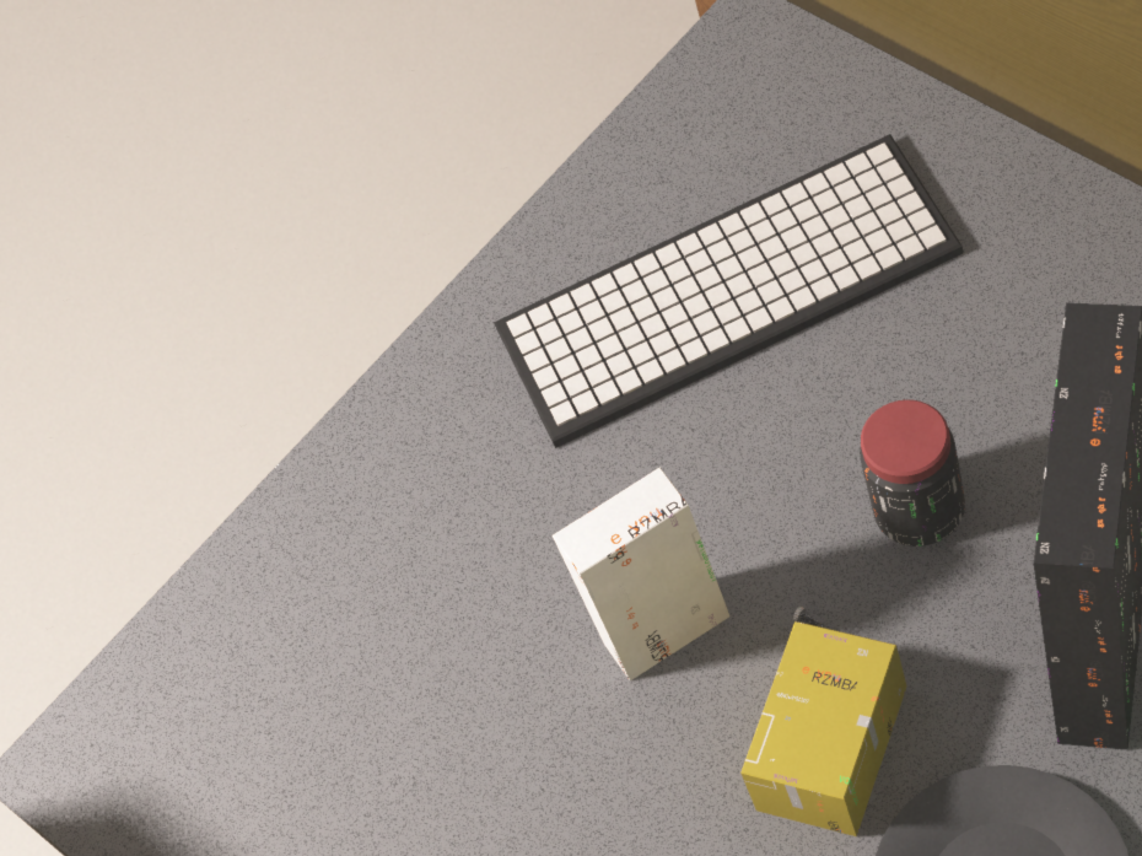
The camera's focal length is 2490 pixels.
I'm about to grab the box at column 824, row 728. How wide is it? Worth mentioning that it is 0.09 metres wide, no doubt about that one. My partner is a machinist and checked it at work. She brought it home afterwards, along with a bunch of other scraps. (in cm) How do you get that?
Real size = 9.0 cm (given)
There's nothing to calculate: the width is 9.0 cm.
